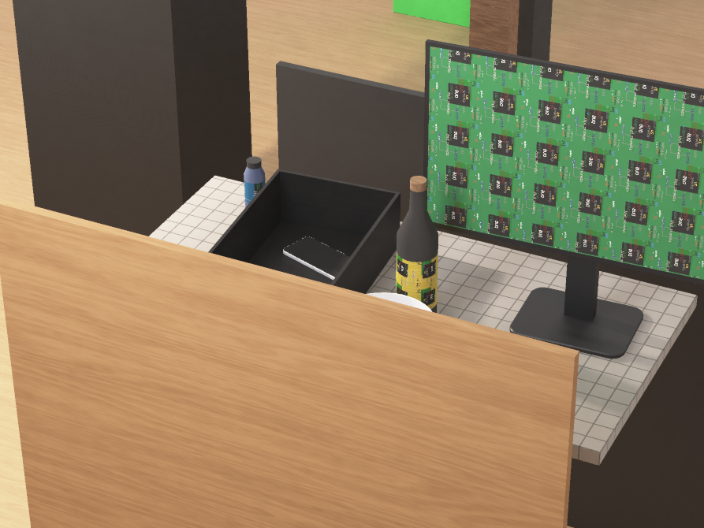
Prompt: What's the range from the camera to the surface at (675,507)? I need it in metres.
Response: 4.4

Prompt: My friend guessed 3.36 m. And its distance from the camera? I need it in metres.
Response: 4.4

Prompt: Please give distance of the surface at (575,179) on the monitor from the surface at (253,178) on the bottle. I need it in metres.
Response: 0.77

